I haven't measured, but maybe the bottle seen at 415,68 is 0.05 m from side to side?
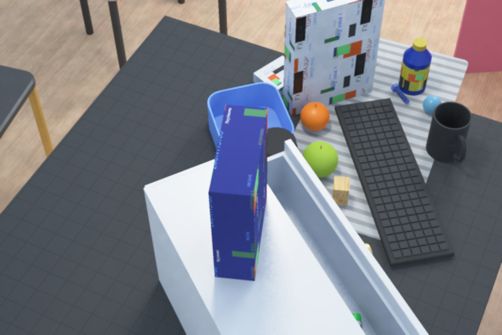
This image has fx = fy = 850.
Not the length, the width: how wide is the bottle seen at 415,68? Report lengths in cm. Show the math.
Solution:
Depth ≈ 190.9 cm
Opposite edges: (402, 64), (429, 69)
Apparent size = √((429 - 402)² + (69 - 64)²) = 27 px
True size = depth × apparent size / focal length = 190.9 × 27 / 850 = 6.1 cm
